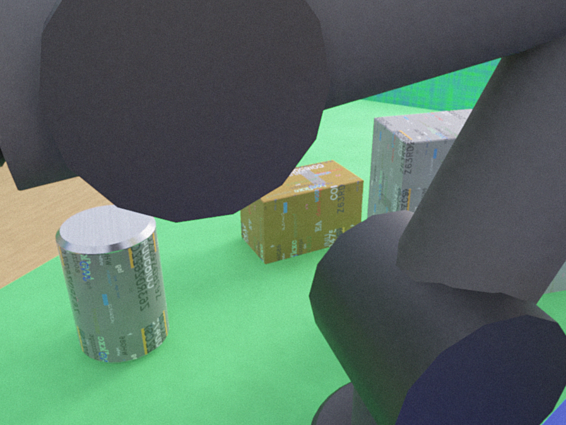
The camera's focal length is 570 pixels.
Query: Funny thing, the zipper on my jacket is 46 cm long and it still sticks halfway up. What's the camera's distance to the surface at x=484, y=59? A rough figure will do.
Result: 23 cm
